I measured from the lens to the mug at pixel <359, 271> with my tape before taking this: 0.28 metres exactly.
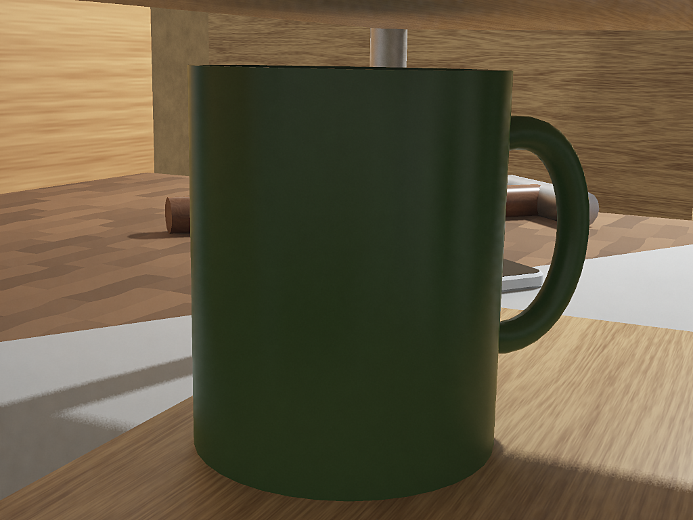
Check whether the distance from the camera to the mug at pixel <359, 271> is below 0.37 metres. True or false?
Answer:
true
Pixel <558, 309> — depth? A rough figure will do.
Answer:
0.37 metres
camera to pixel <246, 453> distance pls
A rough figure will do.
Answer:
0.3 metres
